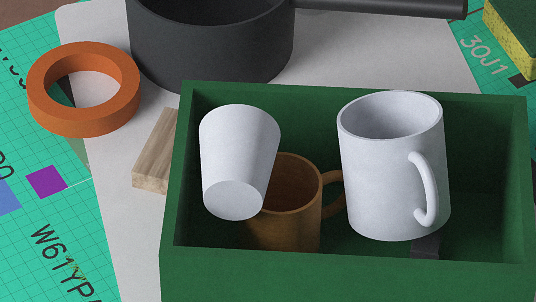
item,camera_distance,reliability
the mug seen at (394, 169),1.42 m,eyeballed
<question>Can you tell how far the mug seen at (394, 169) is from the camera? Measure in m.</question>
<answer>roughly 1.33 m</answer>
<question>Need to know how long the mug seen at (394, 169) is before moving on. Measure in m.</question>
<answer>roughly 0.13 m</answer>
